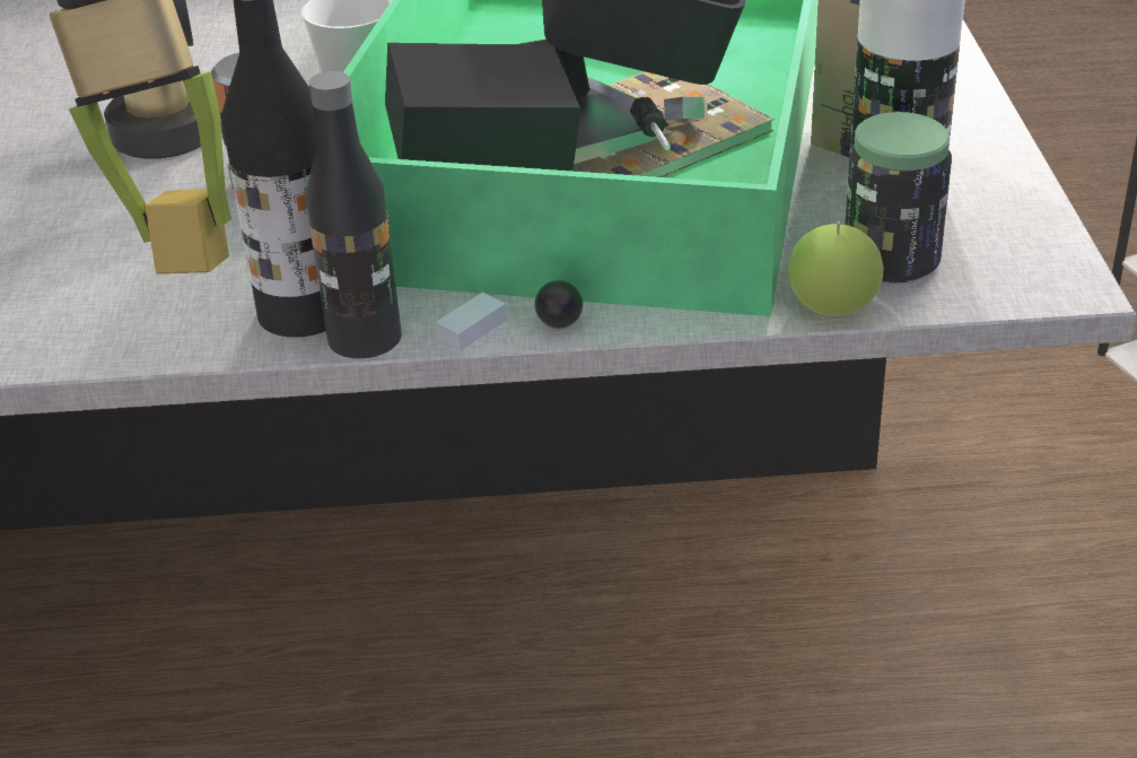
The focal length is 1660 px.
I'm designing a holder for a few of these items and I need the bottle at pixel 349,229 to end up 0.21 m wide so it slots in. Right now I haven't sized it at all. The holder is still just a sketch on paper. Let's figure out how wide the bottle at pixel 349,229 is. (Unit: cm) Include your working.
Distance ≈ 126.2 cm
Opposite edges: (310, 220), (387, 209)
Apparent size = √((387 - 310)² + (220 - 209)²) = 78 px
True size = distance × apparent size / focal length = 126.2 × 78 / 1660 = 5.9 cm
